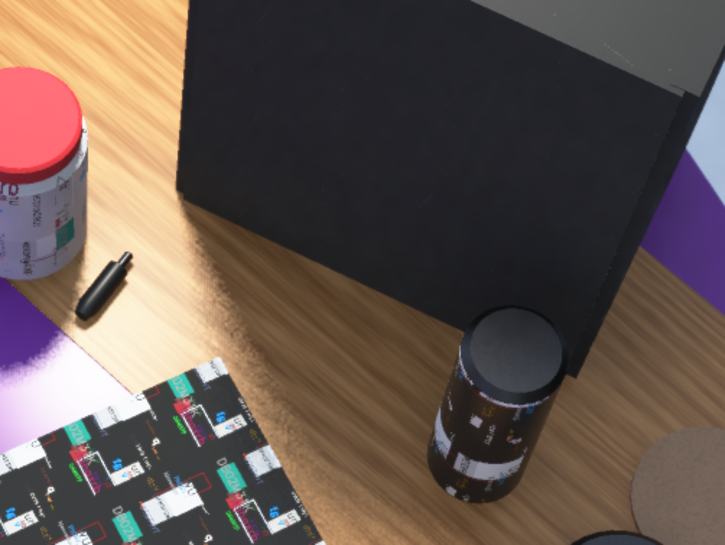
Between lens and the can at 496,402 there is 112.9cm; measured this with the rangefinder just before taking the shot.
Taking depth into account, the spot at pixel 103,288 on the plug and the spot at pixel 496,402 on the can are 25.7cm apart.
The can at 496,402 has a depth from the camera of 112.9cm.
